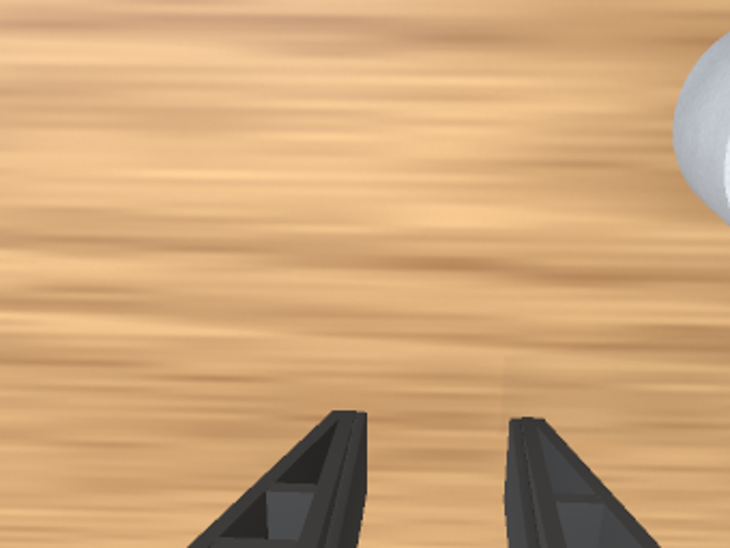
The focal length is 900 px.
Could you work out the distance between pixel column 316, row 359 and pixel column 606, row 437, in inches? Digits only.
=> 2.2
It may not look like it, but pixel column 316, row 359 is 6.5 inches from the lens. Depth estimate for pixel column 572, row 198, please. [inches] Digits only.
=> 5.9
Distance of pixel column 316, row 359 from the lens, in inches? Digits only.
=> 6.5
